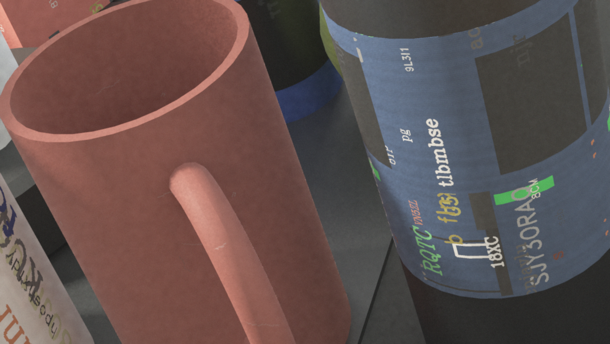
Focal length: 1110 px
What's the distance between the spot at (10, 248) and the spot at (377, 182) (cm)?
roughly 10.1 centimeters

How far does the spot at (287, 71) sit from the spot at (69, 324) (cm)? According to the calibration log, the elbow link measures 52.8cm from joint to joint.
roughly 13.7 centimeters

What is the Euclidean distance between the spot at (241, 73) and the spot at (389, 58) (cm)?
roughly 4.8 centimeters

